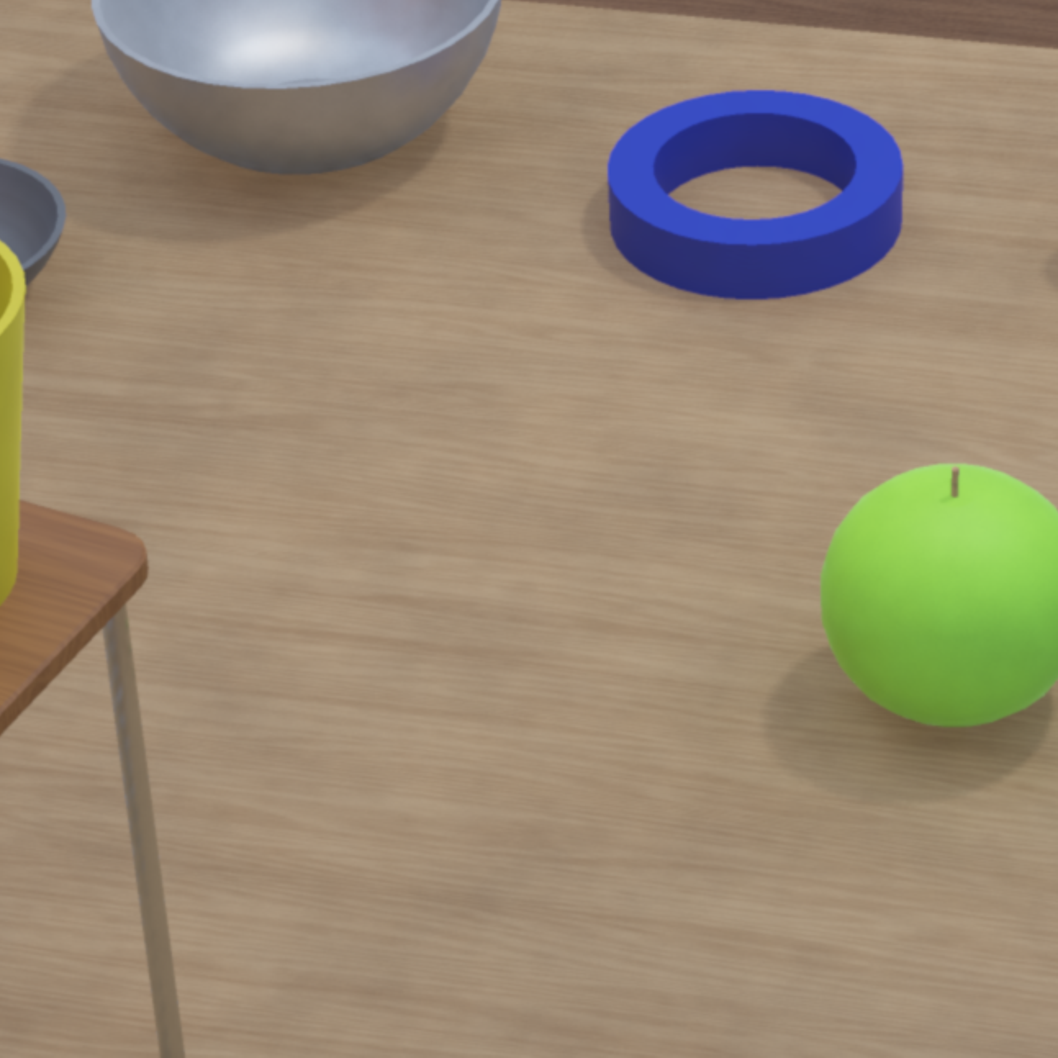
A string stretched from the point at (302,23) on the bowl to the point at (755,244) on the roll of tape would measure 0.26 meters.
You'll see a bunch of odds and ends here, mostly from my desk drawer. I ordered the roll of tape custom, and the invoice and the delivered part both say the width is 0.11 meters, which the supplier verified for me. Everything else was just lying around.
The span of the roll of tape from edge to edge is 0.11 meters.
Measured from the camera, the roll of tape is 1.53 meters away.
